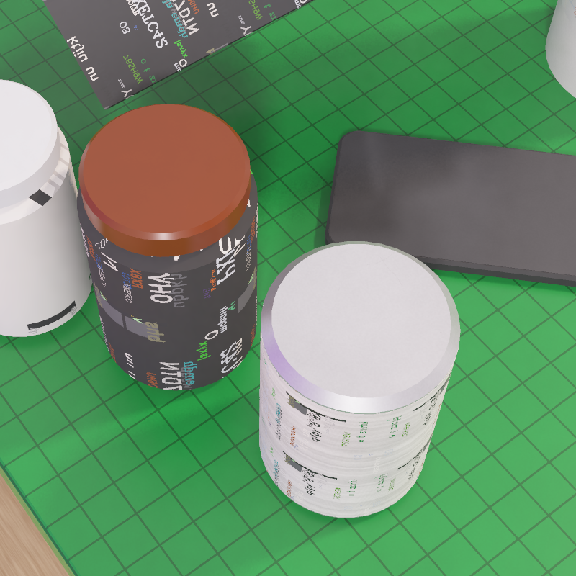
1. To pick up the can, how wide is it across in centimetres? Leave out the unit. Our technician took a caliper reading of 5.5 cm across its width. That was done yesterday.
5.5
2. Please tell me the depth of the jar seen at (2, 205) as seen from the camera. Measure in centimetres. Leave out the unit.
36.7
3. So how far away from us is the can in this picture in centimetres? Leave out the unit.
33
